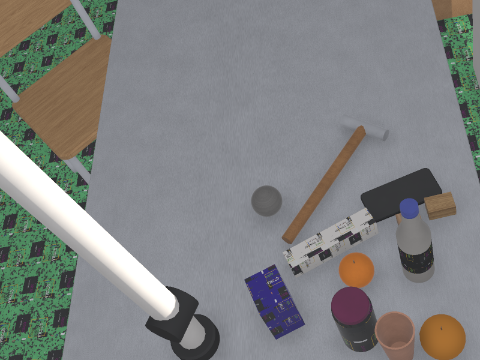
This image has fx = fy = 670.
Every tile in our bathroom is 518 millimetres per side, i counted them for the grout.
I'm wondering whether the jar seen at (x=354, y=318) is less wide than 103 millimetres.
Yes

